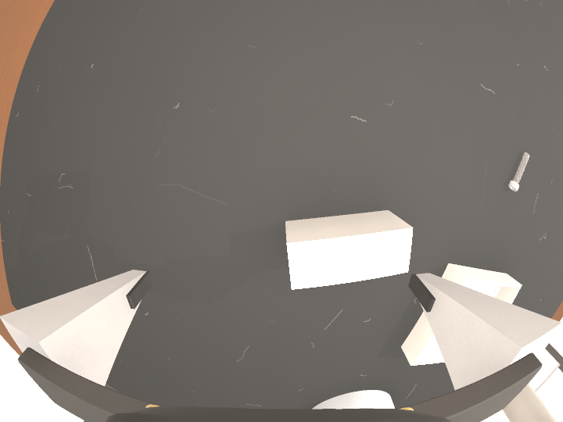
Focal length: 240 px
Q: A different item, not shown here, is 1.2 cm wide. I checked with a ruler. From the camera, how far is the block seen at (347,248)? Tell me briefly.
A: Around 11.1 cm.
